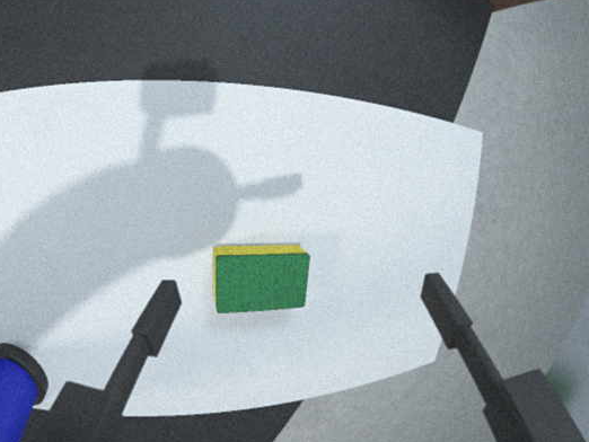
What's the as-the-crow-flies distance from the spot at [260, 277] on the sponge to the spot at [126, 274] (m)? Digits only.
0.133
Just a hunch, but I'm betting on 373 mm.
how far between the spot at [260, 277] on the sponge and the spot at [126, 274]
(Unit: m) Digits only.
0.133
